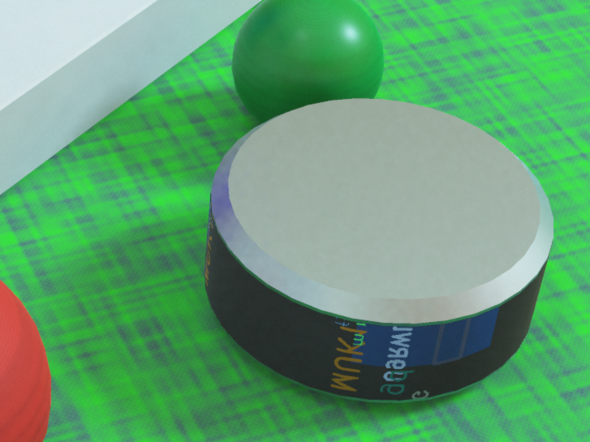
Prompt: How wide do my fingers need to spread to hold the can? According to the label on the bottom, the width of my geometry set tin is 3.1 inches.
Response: That'd be about 3.2 inches.

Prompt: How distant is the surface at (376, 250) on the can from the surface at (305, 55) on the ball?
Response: Just about 3.1 inches.

